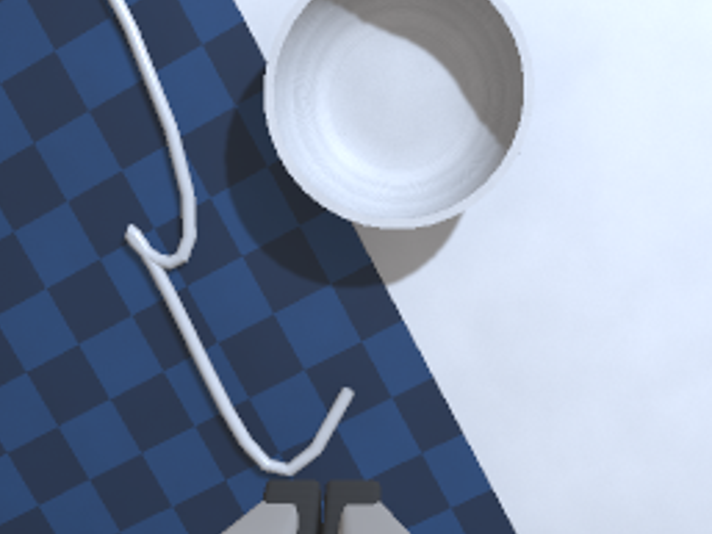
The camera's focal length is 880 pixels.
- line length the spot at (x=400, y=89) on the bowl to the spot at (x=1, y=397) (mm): 182
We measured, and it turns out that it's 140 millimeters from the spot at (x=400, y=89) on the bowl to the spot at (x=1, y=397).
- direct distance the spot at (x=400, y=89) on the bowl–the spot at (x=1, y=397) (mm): 140
